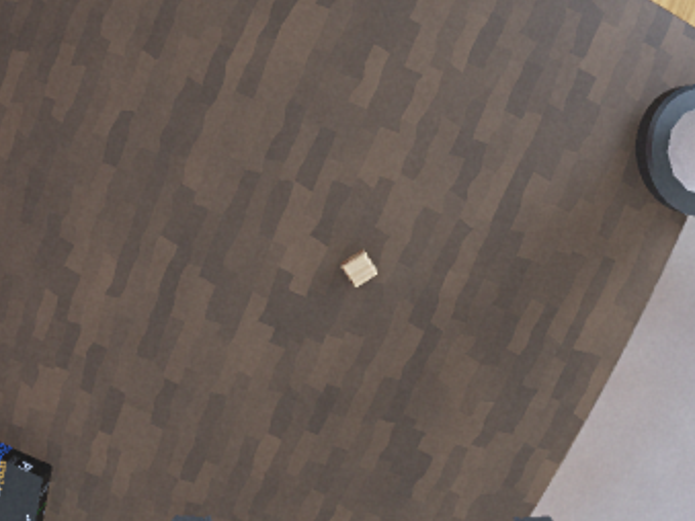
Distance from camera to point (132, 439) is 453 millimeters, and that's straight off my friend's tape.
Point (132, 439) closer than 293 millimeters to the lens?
No
